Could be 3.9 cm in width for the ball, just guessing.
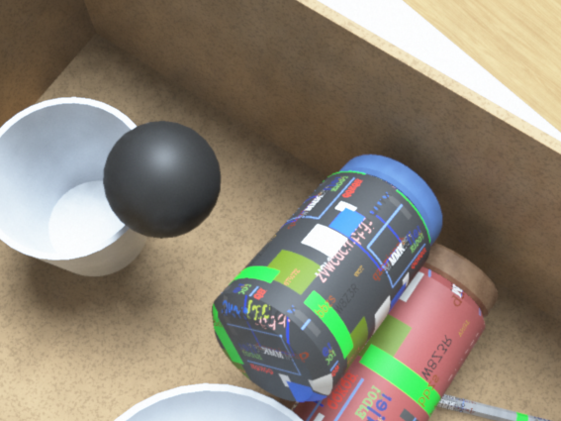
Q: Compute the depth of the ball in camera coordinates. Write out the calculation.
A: Physical size ~ 5.5 cm
Opposite edges: (120, 220), (203, 138)
Size in pixels = sqrt((203 - 120)**2 + (220 - 138)**2) = 117 px
Focal length ~ 810 px
Distance from the camera = focal length * physical size / size in pixels = 810 * 5.5 / 117 = 38.1 cm
